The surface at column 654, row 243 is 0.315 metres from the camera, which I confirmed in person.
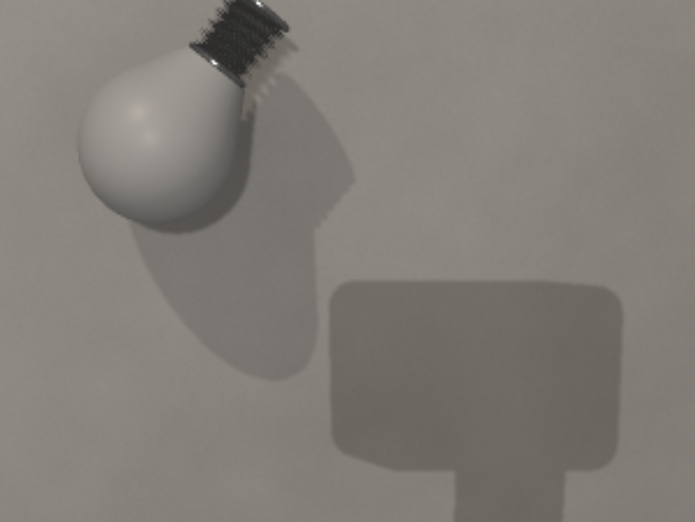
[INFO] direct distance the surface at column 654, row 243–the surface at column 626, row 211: 0.014 metres
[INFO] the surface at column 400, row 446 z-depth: 0.315 metres
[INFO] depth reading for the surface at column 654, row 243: 0.315 metres
